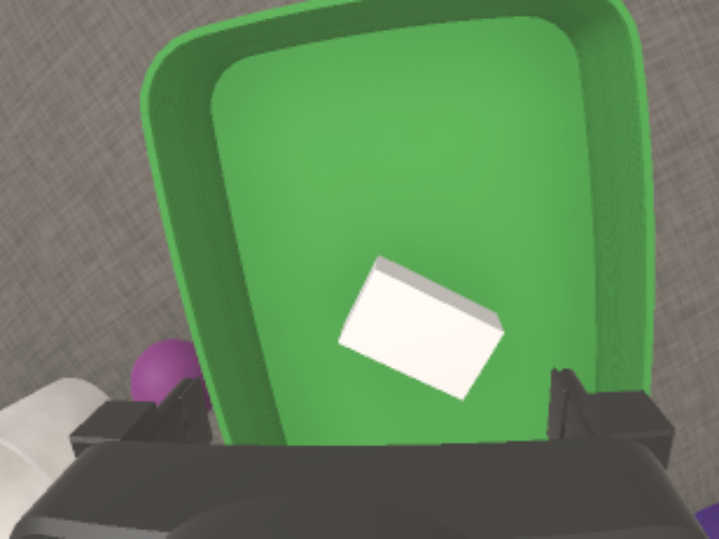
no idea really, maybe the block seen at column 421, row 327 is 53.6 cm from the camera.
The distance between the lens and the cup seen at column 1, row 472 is 24.2 cm.
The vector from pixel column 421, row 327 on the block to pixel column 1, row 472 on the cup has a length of 23.8 cm.
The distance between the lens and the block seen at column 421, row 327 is 22.2 cm.
